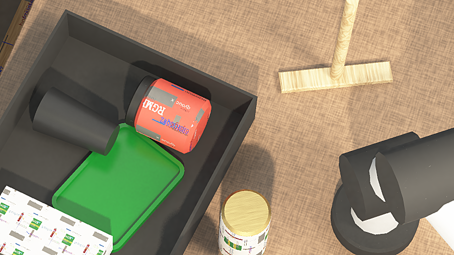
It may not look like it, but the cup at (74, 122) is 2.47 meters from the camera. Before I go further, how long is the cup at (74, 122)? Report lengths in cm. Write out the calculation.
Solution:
Distance from the camera ≈ 247.0 cm (your figure)
Opposite edges: (39, 106), (113, 143)
Apparent size = √((113 - 39)² + (143 - 106)²) = 83 px
Focal length ≈ 1790 px
True size = distance from the camera · apparent size / focal length = 247.0 · 83 / 1790 = 11.5 cm
